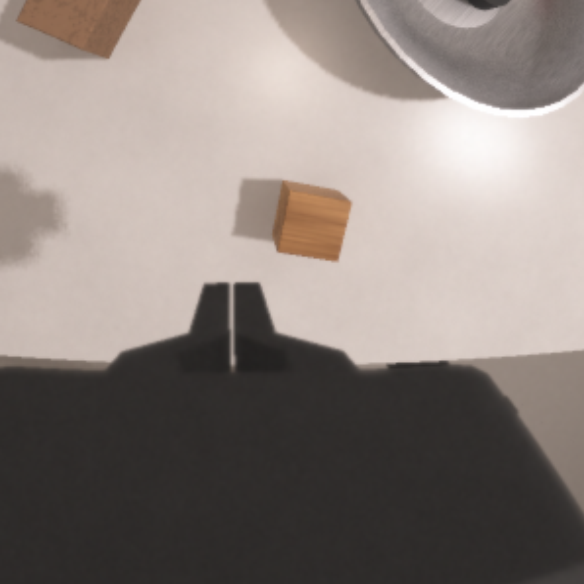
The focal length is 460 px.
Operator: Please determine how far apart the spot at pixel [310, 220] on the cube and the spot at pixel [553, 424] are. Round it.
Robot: 161 centimetres
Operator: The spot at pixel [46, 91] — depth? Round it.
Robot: 21 centimetres
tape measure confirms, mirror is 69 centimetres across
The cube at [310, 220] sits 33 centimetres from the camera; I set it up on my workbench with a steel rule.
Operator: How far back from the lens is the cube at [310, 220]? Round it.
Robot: 33 centimetres
